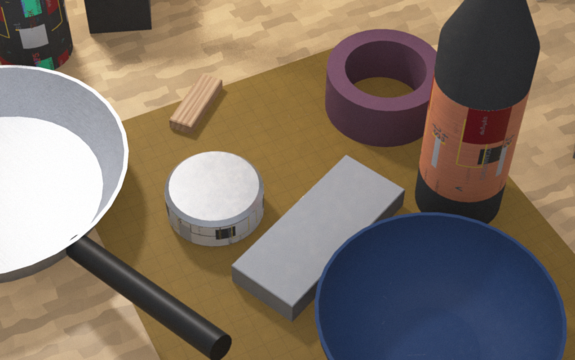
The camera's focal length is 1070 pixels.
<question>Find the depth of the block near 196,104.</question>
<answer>1003 millimeters</answer>
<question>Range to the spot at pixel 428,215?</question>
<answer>863 millimeters</answer>
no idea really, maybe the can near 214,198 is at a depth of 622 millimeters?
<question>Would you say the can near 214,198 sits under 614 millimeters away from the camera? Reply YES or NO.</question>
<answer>NO</answer>
